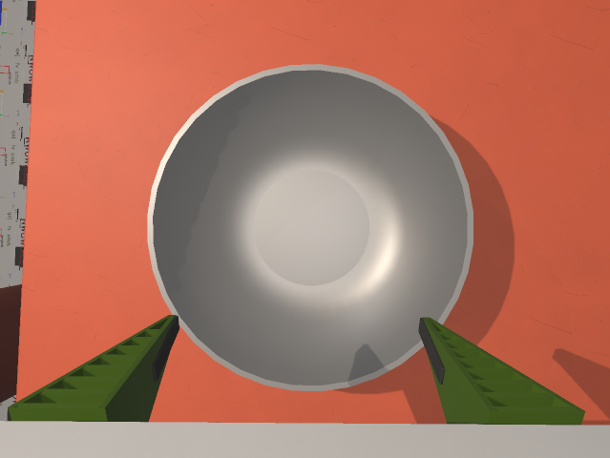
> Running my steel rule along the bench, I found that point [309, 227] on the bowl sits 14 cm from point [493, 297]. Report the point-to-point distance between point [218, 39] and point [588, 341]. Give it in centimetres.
34.3 cm
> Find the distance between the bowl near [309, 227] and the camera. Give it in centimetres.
33 cm
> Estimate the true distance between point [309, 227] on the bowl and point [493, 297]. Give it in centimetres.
14 cm
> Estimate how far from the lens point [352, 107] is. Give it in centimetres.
30 cm
